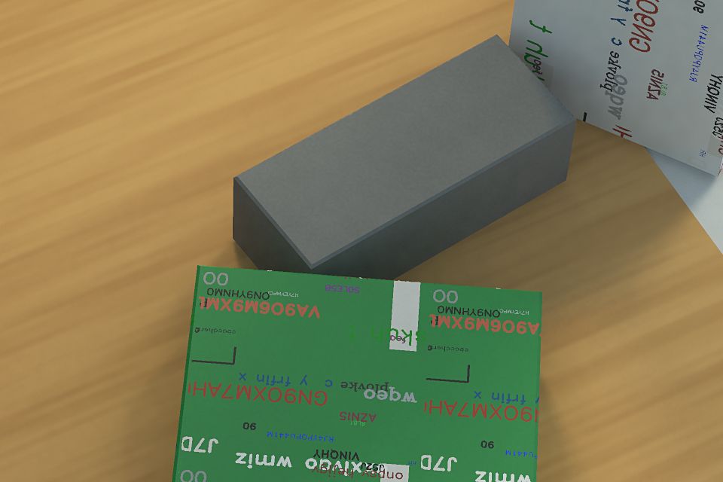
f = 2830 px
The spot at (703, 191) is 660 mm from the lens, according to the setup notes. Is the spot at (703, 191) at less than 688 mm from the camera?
Yes
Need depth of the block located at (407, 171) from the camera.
628 mm
